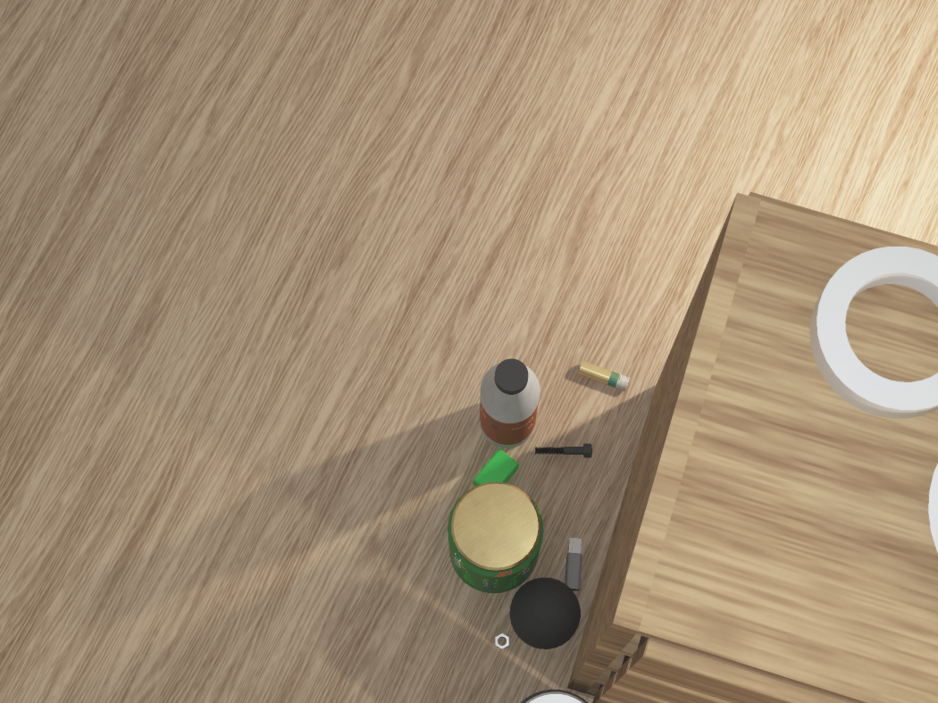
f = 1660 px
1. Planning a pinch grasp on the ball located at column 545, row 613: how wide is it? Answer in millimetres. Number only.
65
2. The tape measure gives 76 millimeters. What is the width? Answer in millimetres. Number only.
76
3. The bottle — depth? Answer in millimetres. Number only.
1766
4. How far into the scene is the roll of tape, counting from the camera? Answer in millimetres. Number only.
1309
